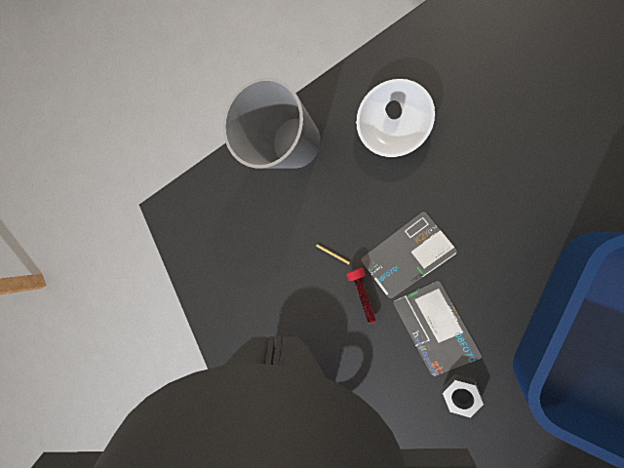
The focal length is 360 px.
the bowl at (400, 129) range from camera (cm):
38.3
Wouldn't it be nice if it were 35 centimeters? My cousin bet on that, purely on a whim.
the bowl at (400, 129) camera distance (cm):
38.3
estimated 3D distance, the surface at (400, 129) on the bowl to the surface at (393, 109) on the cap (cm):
2.2
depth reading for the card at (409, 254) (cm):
38.5
